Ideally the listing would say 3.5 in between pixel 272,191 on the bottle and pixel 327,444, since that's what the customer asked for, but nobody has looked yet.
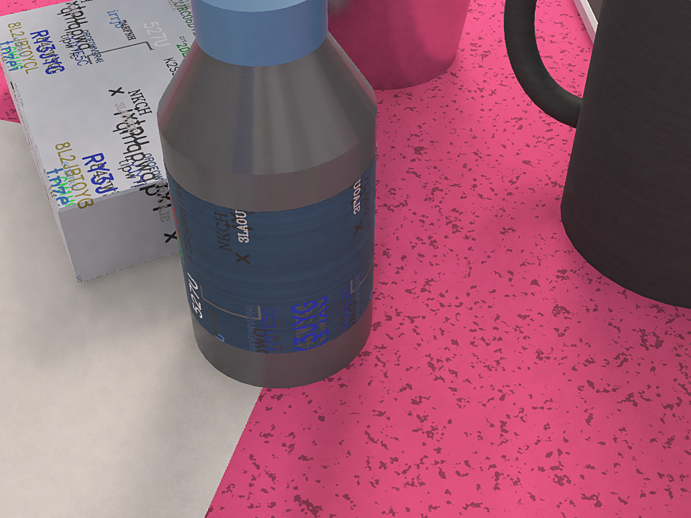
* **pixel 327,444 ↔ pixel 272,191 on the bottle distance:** 2.9 in
